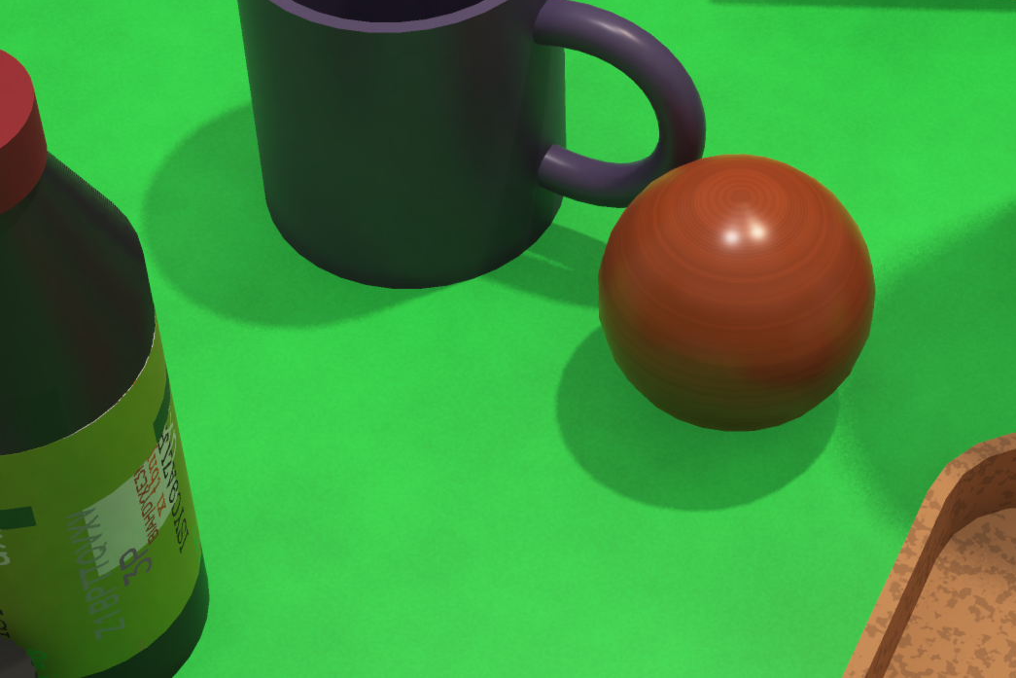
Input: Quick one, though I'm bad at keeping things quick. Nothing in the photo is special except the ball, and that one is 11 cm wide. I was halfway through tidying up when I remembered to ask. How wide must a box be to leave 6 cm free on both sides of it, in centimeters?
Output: 23 cm.
